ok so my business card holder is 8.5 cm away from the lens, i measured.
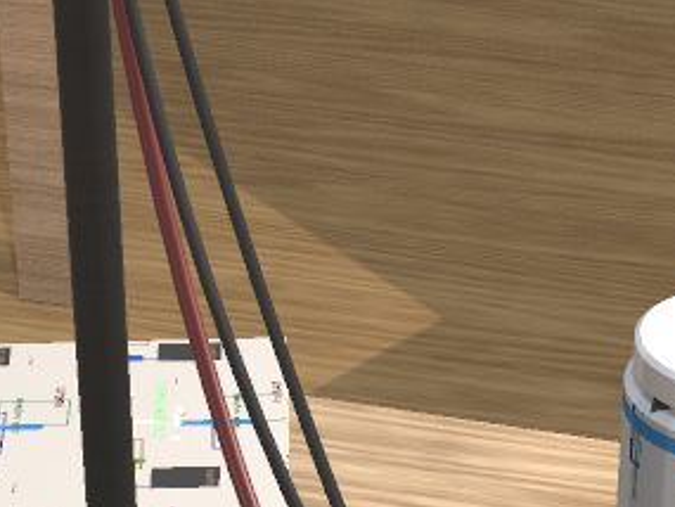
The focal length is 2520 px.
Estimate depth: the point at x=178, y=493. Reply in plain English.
That's 90.6 cm.
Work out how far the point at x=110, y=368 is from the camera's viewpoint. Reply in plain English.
About 69.8 cm from the camera.
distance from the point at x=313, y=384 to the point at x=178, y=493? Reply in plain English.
About 181.5 cm, straight-line.
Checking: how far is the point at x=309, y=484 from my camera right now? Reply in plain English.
Depth: 100.3 cm.
